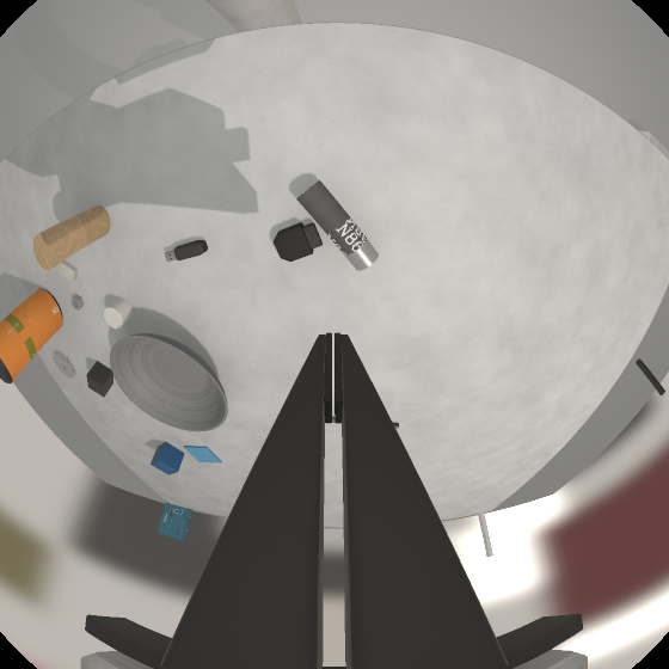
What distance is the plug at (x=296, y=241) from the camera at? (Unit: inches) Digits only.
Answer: 7.6
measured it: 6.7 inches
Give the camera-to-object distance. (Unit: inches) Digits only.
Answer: 6.7
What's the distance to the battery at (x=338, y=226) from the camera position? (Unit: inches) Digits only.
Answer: 6.2
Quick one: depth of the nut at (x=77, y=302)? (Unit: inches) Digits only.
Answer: 7.9
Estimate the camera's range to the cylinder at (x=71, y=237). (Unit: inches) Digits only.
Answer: 4.9
